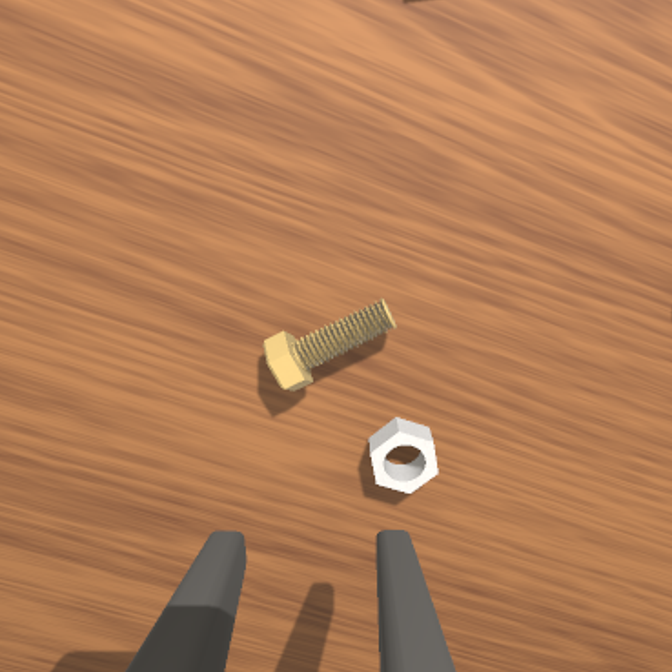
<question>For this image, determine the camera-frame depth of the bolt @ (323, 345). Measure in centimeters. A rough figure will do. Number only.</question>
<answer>14</answer>
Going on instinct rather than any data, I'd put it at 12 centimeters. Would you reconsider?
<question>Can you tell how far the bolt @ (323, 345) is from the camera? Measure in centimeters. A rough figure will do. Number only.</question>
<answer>14</answer>
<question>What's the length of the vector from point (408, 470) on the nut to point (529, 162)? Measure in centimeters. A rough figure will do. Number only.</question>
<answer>8</answer>
